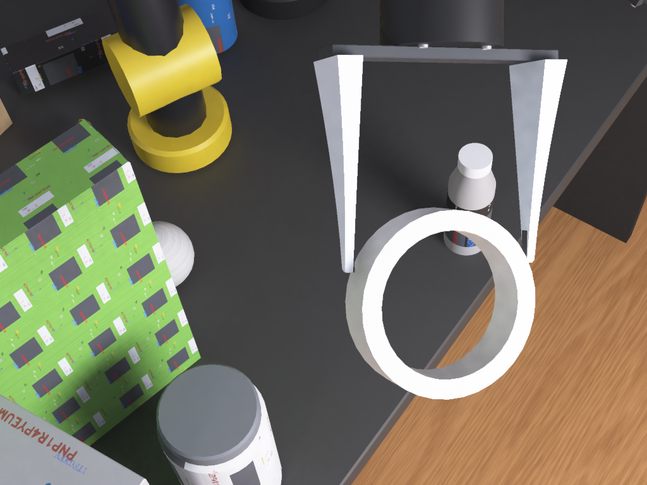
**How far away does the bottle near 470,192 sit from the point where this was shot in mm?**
849

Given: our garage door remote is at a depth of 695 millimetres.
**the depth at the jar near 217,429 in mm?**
685

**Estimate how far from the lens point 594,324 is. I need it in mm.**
1576

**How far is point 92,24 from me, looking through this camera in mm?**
1084

